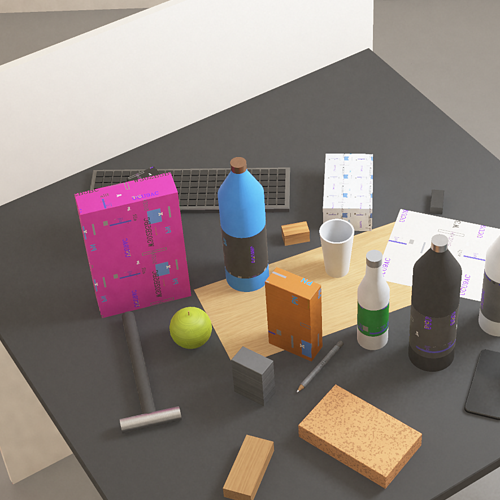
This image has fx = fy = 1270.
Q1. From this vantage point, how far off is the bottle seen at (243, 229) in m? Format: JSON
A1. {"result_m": 2.43}

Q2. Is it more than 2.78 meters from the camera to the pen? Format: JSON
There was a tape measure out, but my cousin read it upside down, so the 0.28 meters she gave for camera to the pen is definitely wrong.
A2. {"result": false}

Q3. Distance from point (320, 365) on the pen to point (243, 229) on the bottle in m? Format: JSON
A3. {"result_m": 0.3}

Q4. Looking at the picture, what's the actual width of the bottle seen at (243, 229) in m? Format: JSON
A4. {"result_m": 0.09}

